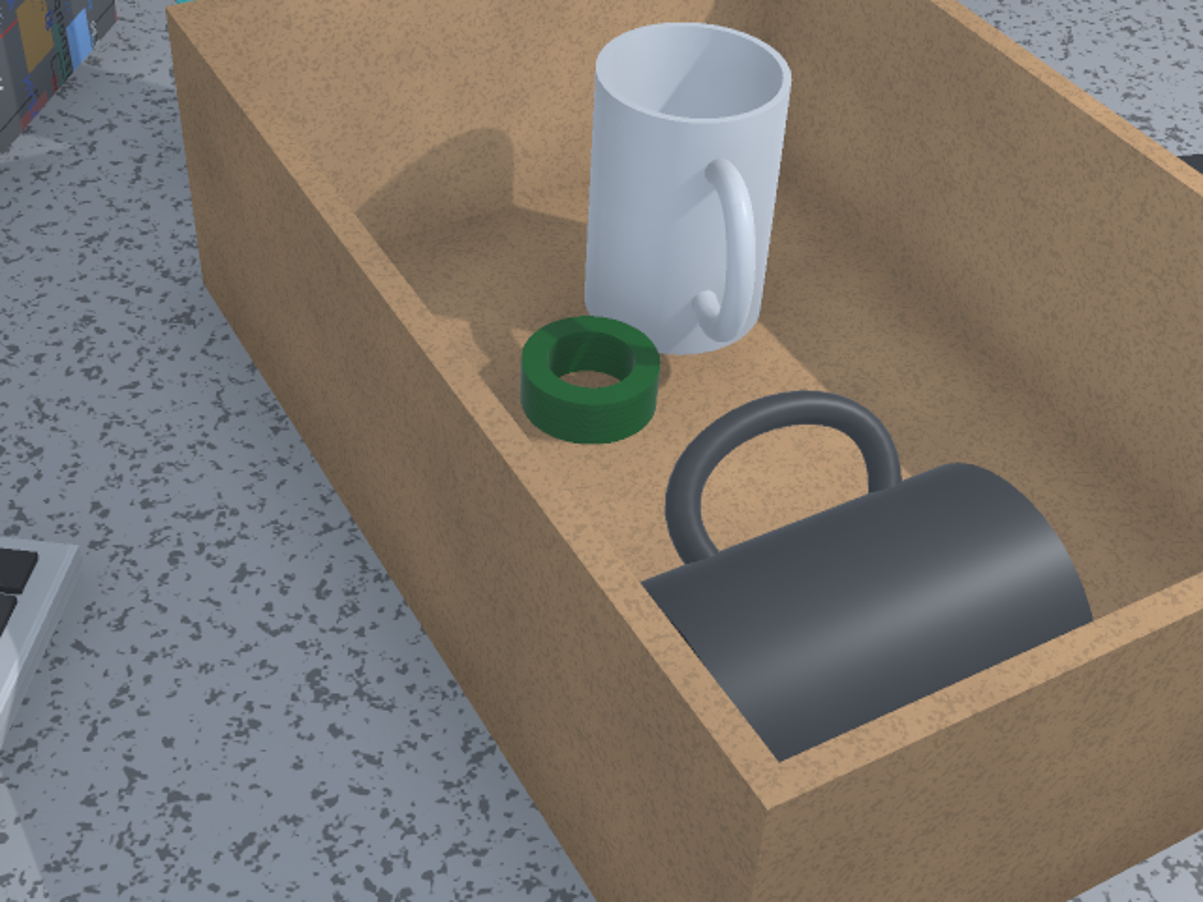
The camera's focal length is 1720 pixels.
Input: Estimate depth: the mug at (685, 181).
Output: 60.2 cm.
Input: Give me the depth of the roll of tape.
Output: 63.9 cm.
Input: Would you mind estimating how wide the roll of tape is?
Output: 4.8 cm.
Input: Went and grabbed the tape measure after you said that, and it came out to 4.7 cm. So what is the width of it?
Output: 4.7 cm.
